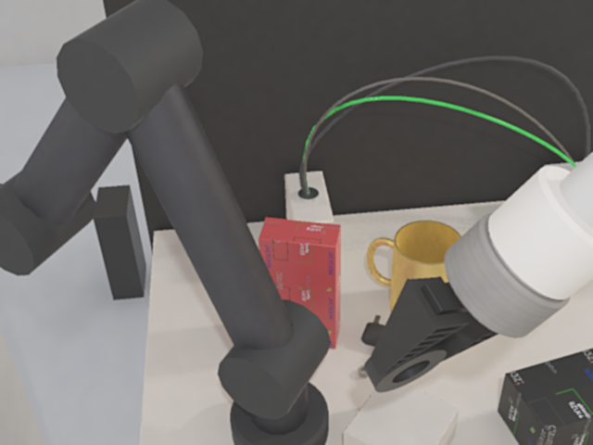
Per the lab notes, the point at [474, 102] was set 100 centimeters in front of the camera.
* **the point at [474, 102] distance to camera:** 100 centimeters
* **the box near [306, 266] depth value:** 82 centimeters
